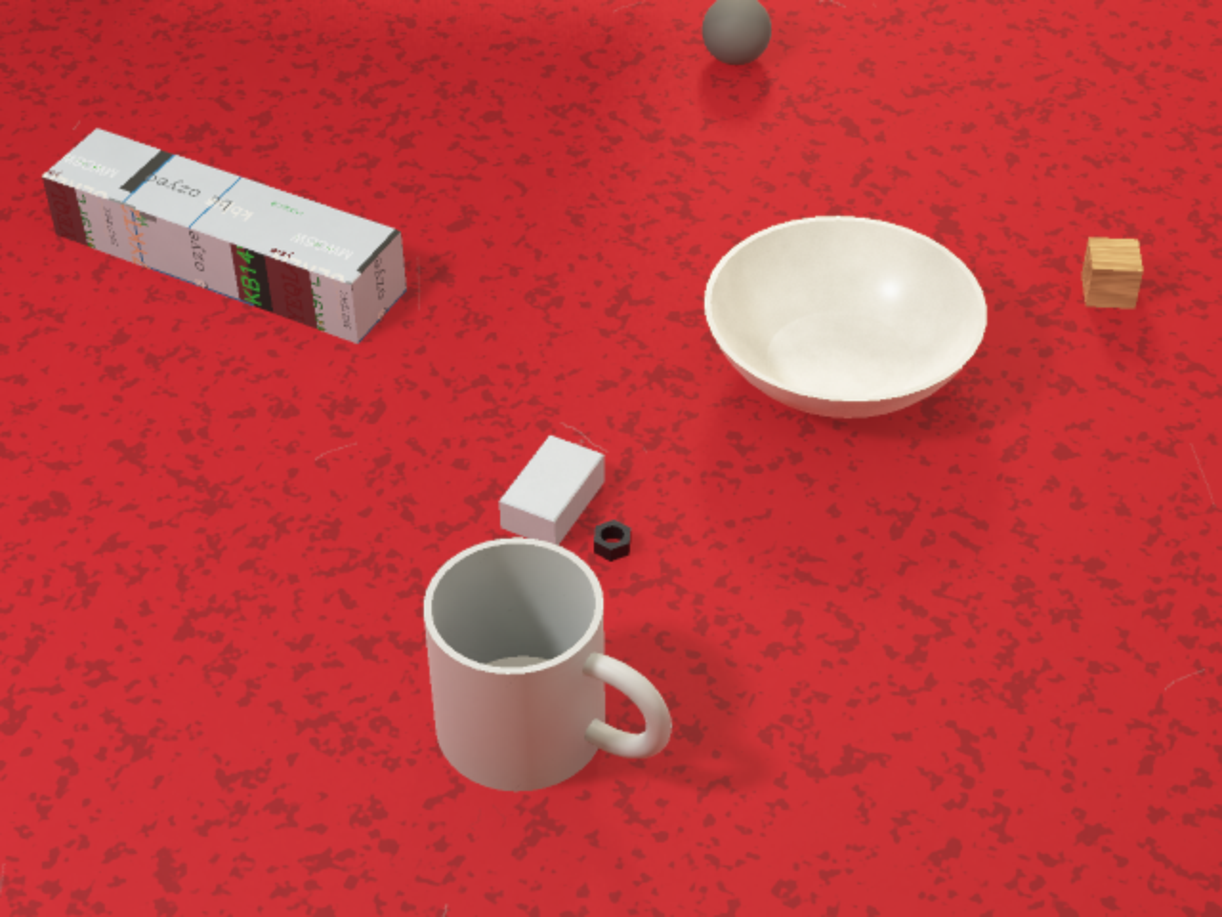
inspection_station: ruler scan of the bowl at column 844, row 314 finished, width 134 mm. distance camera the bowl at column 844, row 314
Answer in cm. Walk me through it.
Physical size = 13.4 cm (as stated)
Endpoints: (707, 317), (986, 317)
Size in the image = 986 - 707 = 279 px
Focal length ≈ 2150 px
Depth = focal length * physical size / size in the image = 2150 * 13.4 / 279 = 103.3 cm
